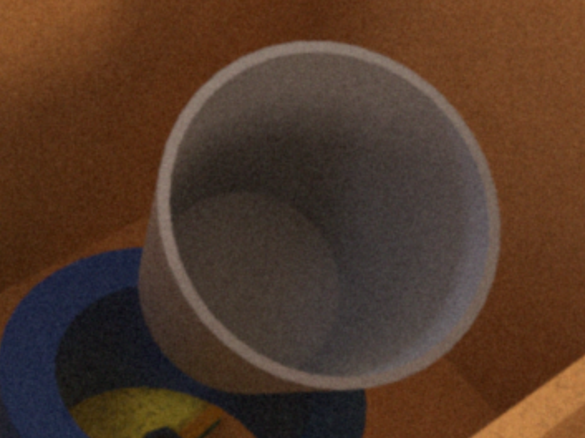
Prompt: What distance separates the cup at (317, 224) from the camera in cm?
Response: Around 51.5cm

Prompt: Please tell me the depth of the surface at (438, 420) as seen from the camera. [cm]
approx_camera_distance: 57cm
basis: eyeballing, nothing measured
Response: Around 62cm

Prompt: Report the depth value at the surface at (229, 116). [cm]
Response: Around 45.8cm

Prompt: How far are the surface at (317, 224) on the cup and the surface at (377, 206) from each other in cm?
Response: Around 3.2cm

